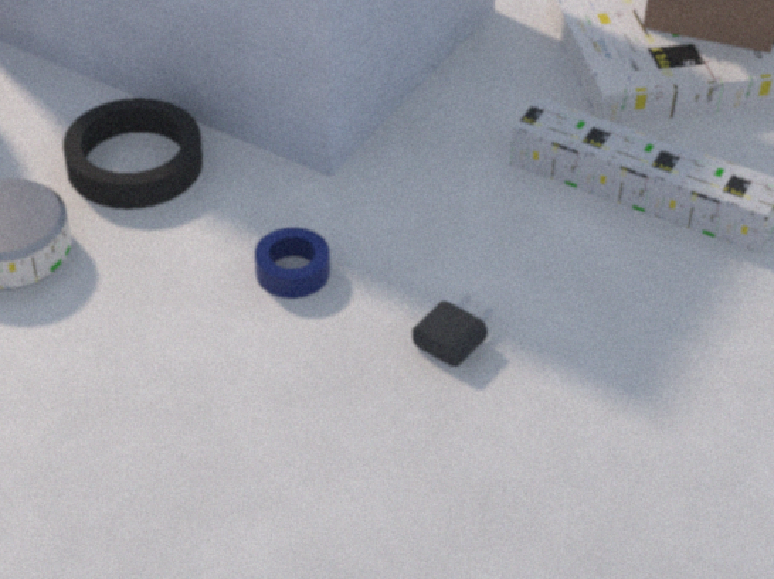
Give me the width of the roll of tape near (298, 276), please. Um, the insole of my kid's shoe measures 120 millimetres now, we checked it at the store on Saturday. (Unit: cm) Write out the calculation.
Distance ≈ 103.3 cm
Endpoints: (255, 262), (329, 262)
Size in the image = 329 − 255 = 74 px
Focal length ≈ 1510 px
Real size = distance × size in the image / focal length = 103.3 × 74 / 1510 = 5.1 cm
